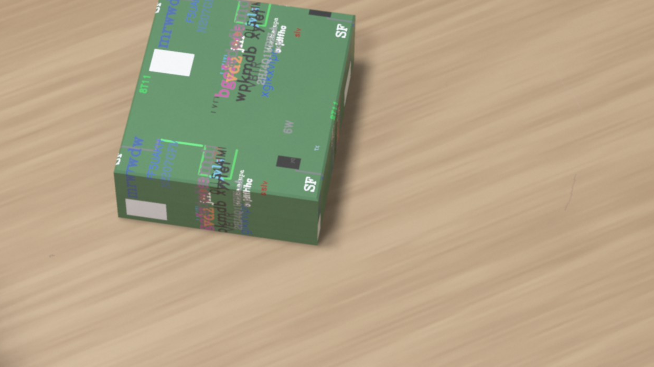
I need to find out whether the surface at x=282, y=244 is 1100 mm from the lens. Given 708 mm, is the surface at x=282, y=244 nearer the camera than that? No.
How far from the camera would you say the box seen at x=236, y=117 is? Approx. 865 mm.
